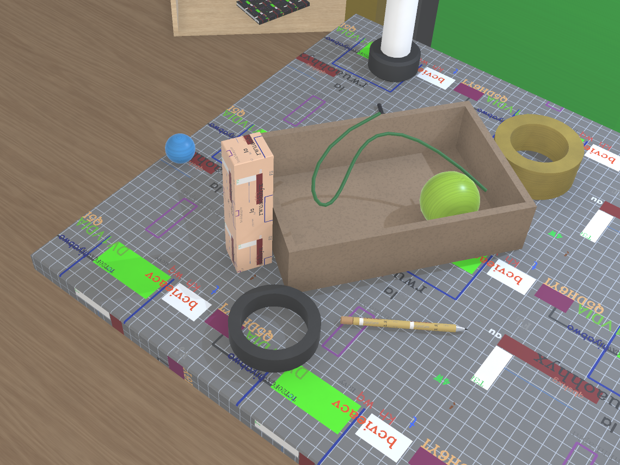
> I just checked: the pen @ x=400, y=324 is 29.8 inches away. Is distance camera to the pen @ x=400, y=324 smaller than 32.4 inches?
Yes
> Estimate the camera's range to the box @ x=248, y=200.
Depth: 28.7 inches.
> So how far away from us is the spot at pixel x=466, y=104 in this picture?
It's 34.9 inches away.
